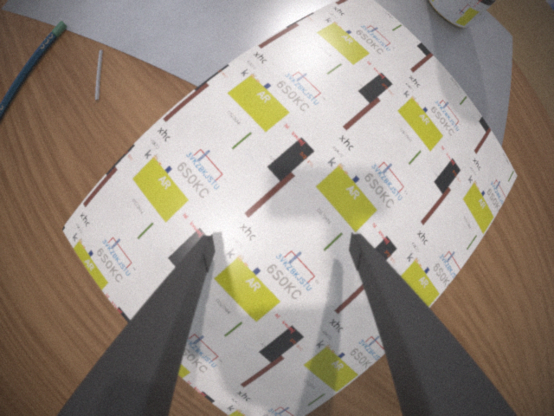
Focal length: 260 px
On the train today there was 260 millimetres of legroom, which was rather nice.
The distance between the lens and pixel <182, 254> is 139 millimetres.
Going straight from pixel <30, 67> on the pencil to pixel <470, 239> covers 397 millimetres.
